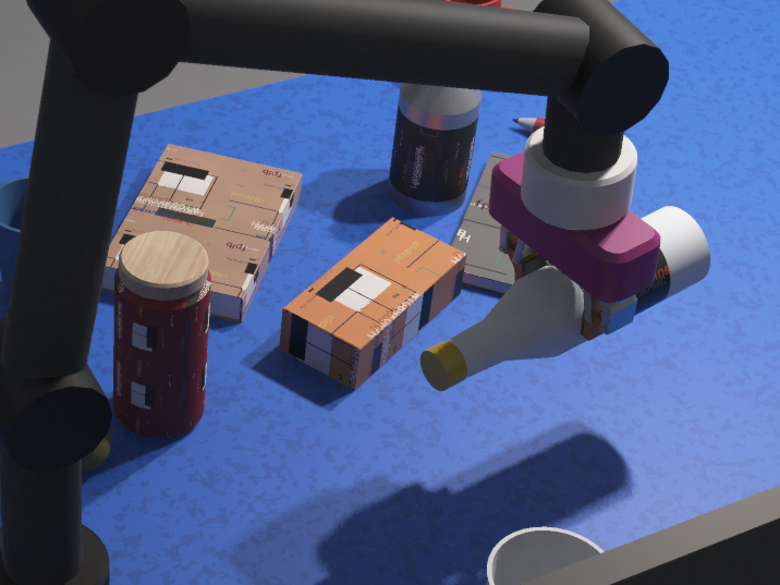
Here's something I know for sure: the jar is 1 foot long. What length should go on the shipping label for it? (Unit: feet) 1
